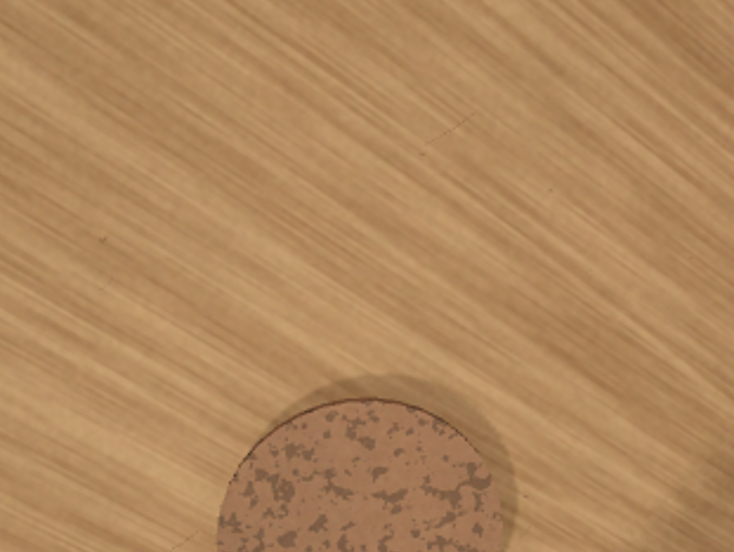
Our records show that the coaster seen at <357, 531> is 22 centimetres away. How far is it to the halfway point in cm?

11 centimetres.

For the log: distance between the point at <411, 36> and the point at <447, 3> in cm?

1.4 centimetres.

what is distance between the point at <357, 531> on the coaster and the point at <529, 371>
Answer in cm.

7.7 centimetres.

